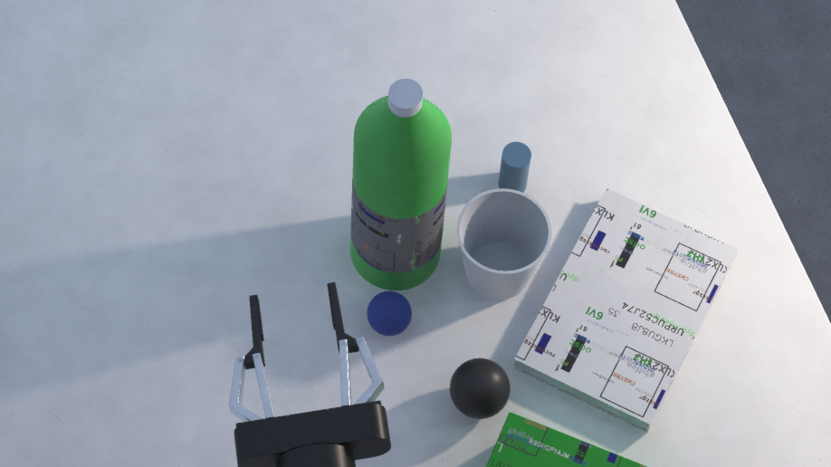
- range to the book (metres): 2.48
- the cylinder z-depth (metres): 2.5
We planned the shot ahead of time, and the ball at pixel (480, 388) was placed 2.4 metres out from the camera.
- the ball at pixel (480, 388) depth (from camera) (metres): 2.4
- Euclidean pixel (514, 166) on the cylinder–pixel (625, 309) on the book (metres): 0.17
